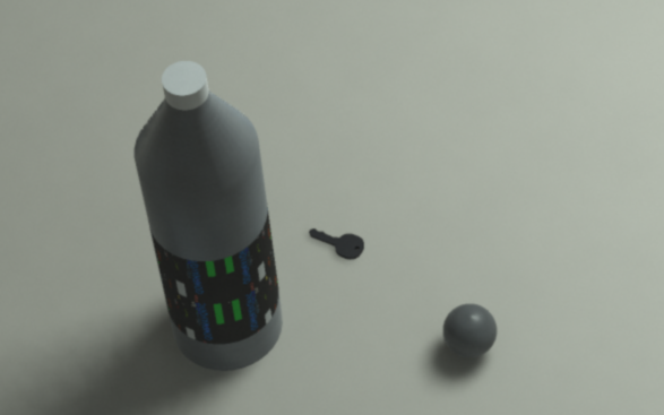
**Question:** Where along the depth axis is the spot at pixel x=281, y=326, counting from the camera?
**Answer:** about 1.57 meters

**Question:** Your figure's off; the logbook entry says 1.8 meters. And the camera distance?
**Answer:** 1.8 meters

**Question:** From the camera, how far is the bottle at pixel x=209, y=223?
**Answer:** about 1.59 meters

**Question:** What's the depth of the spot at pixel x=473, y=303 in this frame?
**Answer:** about 1.76 meters

